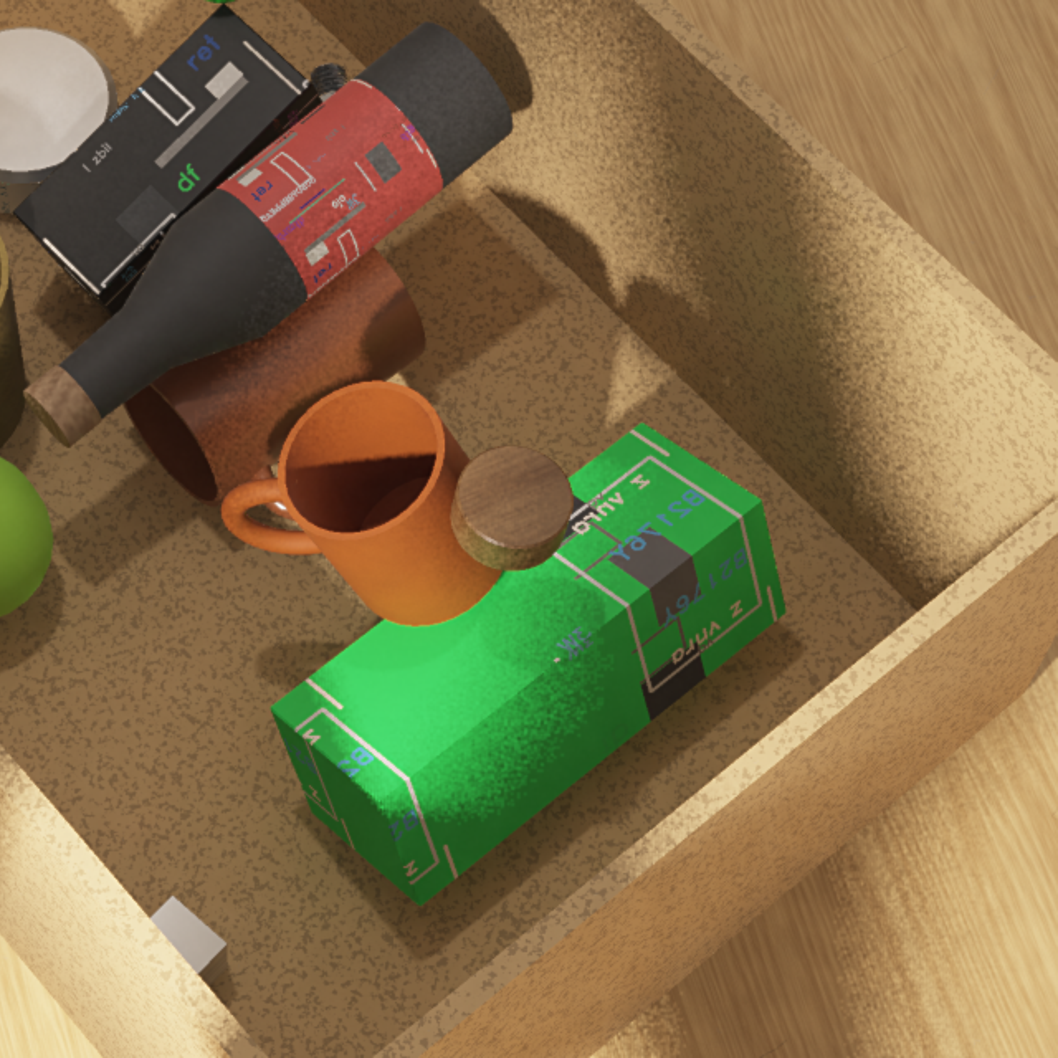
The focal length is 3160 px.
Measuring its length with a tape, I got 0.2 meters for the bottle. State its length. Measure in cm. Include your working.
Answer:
True size ≈ 20.0 cm, as given
Answer: 20.0 cm
